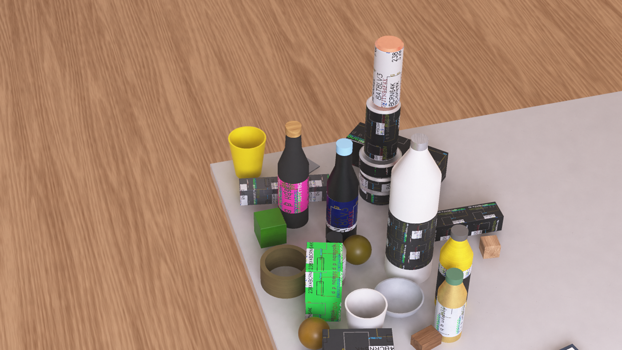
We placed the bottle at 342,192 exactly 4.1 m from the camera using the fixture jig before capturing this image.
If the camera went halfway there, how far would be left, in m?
2.05
